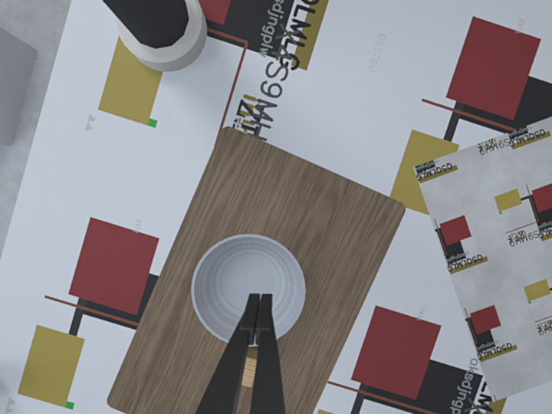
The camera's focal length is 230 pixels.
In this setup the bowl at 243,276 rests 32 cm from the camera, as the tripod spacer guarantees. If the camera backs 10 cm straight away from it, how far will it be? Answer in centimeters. 42 cm.
